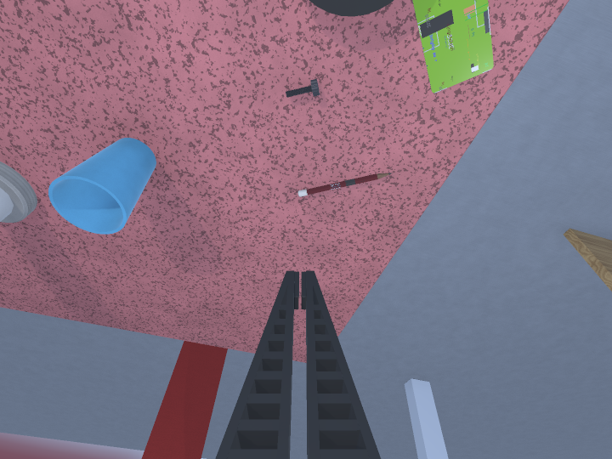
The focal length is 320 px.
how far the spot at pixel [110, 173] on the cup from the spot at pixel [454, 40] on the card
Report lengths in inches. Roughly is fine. 13
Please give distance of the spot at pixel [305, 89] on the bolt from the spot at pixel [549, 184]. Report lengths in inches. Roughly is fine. 47
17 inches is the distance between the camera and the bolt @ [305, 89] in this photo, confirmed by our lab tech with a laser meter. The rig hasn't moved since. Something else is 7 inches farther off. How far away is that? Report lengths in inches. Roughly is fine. 24
